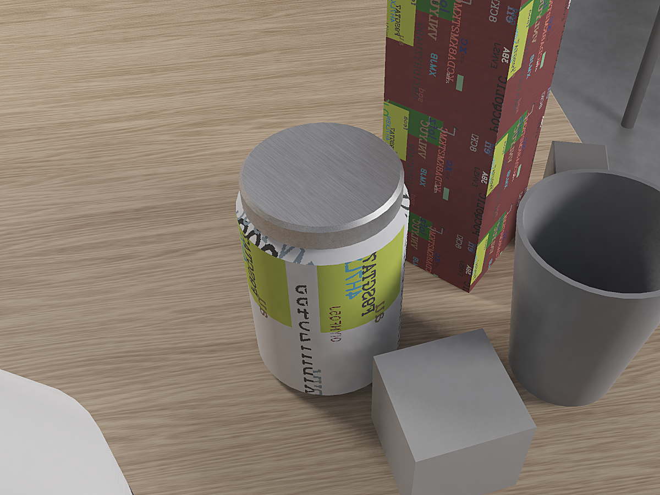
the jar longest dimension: 15cm
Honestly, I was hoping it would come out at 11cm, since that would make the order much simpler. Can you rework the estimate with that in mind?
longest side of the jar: 15cm
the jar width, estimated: 8cm
